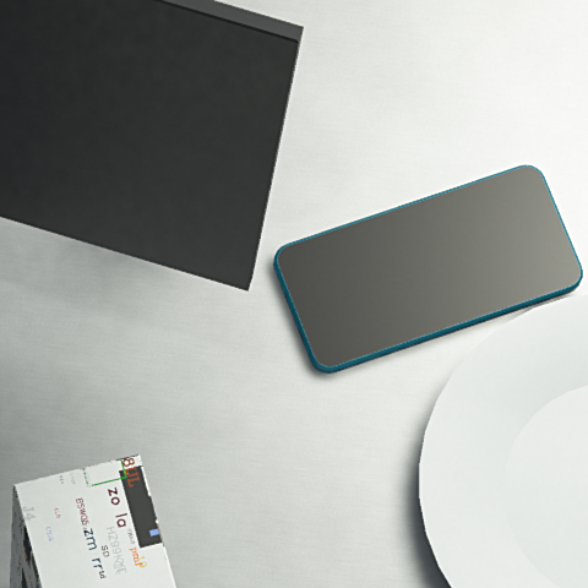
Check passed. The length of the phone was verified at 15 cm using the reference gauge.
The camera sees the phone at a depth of 212 cm.
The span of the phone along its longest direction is 15 cm.
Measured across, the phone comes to 7 cm.
